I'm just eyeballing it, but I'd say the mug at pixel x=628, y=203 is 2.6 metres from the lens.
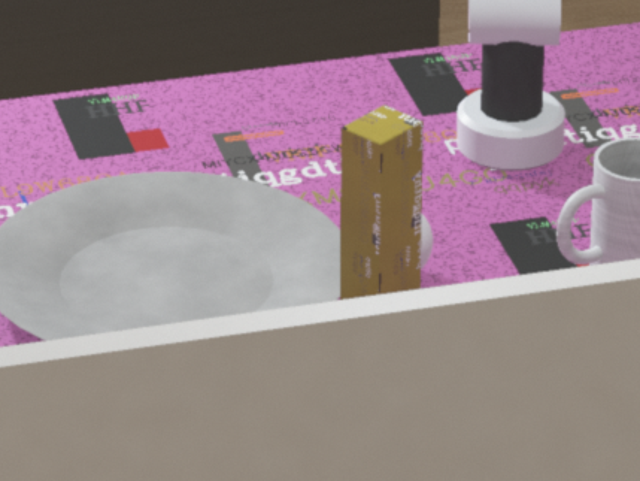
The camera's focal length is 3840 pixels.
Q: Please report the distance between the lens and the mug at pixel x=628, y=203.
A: 2.75 metres
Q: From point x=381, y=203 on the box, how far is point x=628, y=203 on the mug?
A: 0.22 metres
